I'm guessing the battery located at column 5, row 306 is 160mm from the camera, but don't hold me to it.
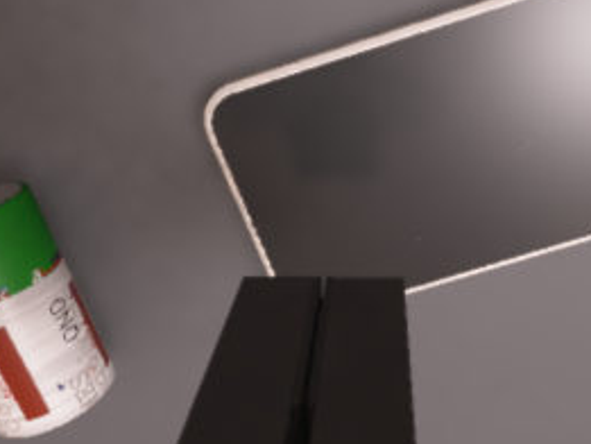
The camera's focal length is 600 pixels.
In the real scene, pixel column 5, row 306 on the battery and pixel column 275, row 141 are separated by 78mm, point to point.
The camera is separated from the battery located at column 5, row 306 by 162mm.
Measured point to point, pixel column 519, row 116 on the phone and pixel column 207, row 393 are 109mm apart.
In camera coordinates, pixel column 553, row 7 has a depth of 142mm.
